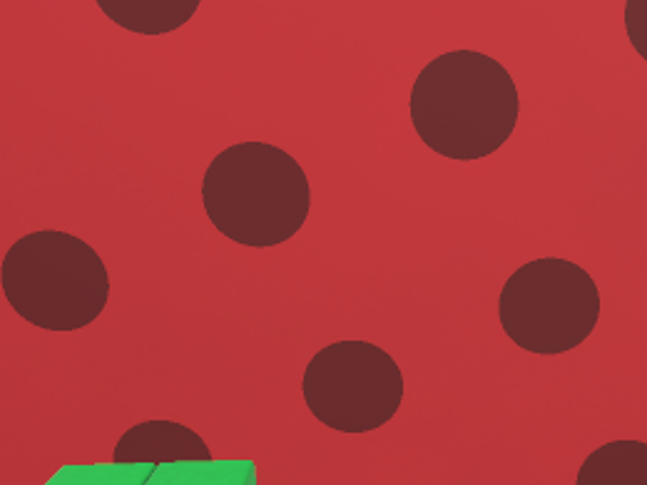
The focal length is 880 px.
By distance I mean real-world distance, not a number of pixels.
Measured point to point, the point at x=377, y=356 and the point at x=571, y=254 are 38 mm apart.
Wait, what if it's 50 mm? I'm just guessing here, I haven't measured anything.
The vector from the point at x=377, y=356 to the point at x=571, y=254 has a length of 38 mm.
